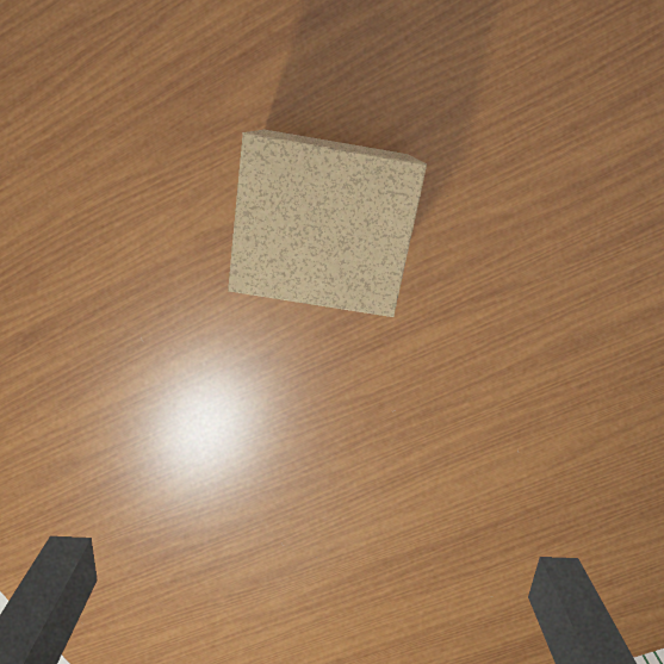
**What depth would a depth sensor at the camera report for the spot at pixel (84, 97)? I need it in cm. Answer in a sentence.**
The spot at pixel (84, 97) is at a depth of 38.9 cm.

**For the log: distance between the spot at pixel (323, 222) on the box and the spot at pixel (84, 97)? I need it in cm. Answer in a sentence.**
Taking depth into account, the spot at pixel (323, 222) on the box and the spot at pixel (84, 97) are 21.3 cm apart.

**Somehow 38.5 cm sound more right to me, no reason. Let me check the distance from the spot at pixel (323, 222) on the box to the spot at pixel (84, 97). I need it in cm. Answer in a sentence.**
From the spot at pixel (323, 222) on the box to the spot at pixel (84, 97) it is 21.3 cm.

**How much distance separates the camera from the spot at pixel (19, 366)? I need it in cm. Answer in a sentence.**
Seen from the camera, the spot at pixel (19, 366) lies at a depth of 47.1 cm.

